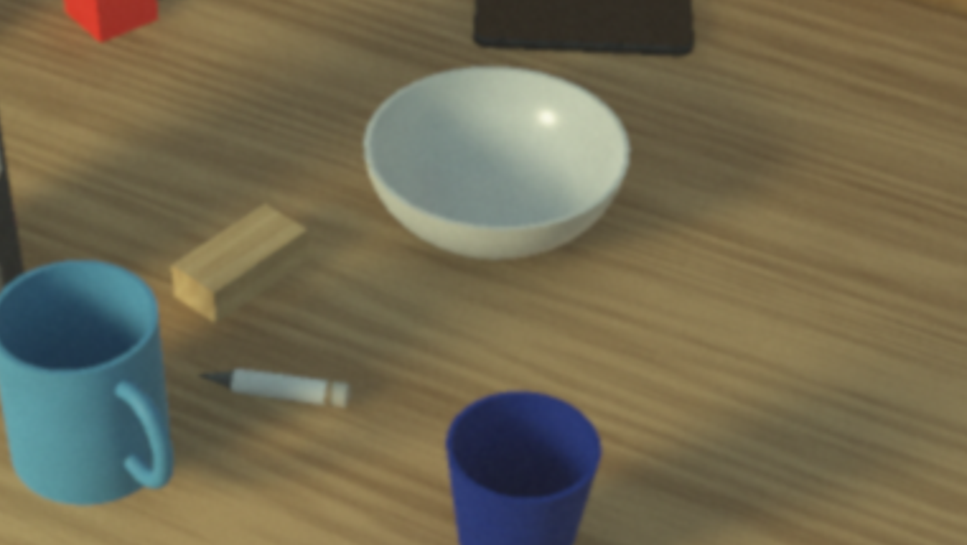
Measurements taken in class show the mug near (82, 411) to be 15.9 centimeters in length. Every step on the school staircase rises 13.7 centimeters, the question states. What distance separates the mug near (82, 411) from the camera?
126.1 centimeters.
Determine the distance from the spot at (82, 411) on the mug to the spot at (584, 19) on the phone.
66.1 centimeters.
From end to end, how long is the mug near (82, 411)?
15.9 centimeters.
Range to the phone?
169.4 centimeters.
